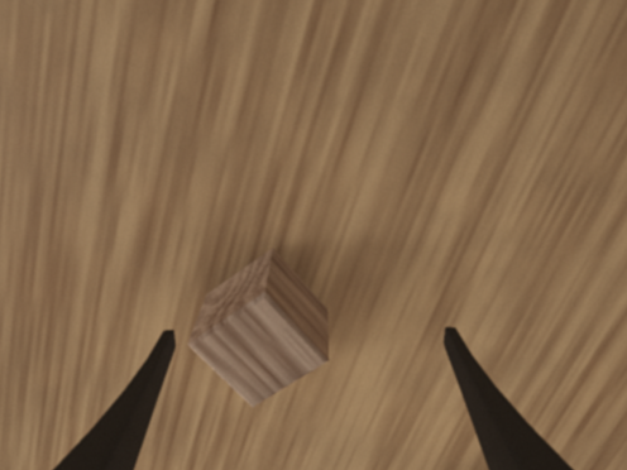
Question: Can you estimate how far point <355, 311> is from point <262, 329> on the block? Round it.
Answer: approx. 5 cm

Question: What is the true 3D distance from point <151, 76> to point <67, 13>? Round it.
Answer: approx. 3 cm

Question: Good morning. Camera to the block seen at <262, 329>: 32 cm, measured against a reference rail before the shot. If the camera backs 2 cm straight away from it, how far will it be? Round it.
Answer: 34 cm

